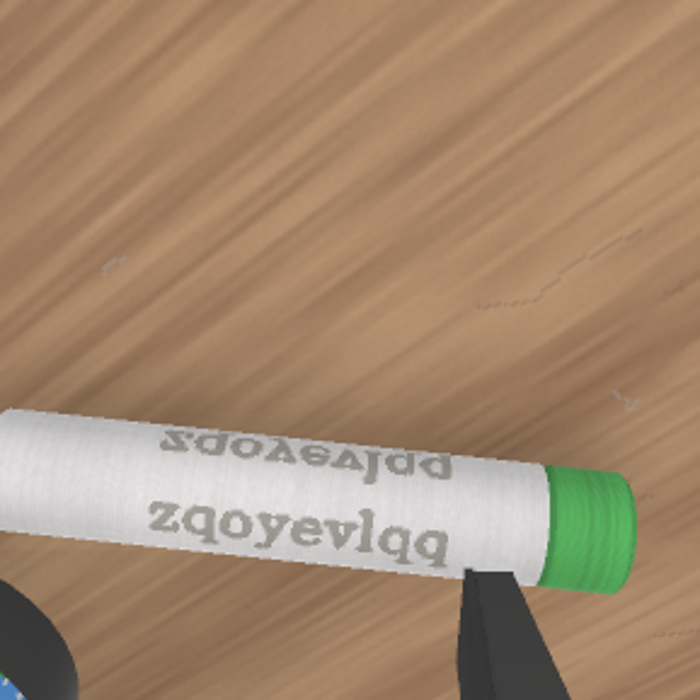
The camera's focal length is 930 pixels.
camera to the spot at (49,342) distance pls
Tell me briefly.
It's about 5.3 in away.
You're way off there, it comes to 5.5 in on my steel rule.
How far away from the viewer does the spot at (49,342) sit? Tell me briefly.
The camera is 5.5 in from the spot at (49,342).
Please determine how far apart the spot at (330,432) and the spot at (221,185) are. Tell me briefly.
1.7 in
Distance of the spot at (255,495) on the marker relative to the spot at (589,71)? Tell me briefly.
Straight line: 2.9 in.
